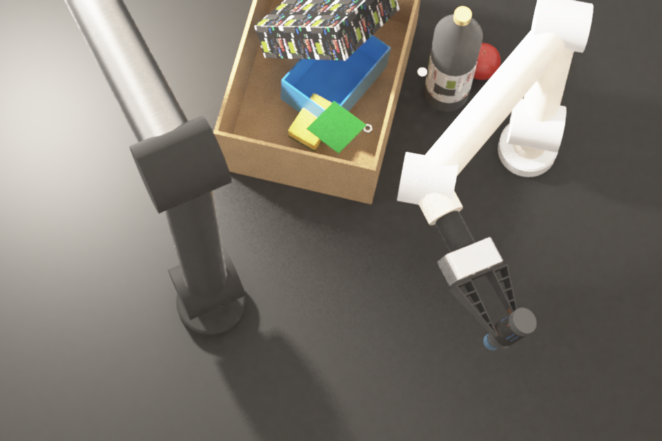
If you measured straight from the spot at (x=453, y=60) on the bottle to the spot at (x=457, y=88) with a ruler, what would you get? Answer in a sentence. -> Measured in 3D, the distance from the spot at (x=453, y=60) on the bottle to the spot at (x=457, y=88) is 0.12 meters.
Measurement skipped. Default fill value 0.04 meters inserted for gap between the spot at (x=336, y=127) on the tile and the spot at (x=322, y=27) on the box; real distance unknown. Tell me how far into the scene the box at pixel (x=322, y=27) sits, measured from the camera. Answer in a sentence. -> The box at pixel (x=322, y=27) sits 2.38 meters from the camera.
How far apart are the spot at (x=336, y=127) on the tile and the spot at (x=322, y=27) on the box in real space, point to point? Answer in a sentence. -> From the spot at (x=336, y=127) on the tile to the spot at (x=322, y=27) on the box it is 0.2 meters.
